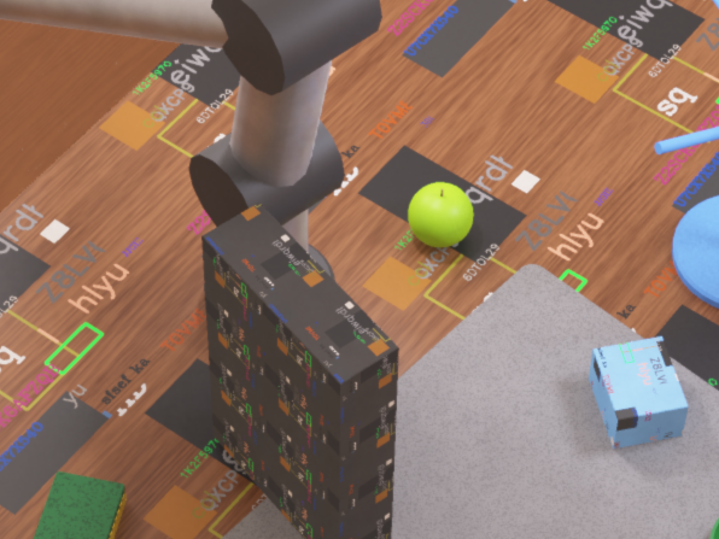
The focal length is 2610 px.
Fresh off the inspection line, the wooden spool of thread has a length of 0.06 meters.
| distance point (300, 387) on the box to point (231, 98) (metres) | 0.58 |
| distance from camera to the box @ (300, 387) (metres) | 2.14 |
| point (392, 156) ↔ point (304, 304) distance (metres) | 0.51 |
